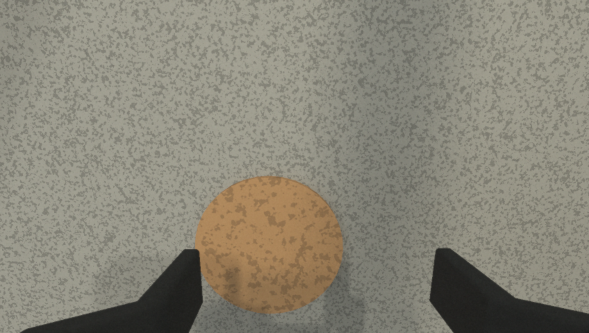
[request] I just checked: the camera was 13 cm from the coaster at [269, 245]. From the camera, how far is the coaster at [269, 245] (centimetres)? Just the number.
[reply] 13
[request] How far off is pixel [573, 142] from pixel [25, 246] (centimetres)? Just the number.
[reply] 27
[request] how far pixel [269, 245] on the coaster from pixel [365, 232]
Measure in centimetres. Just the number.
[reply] 4.8
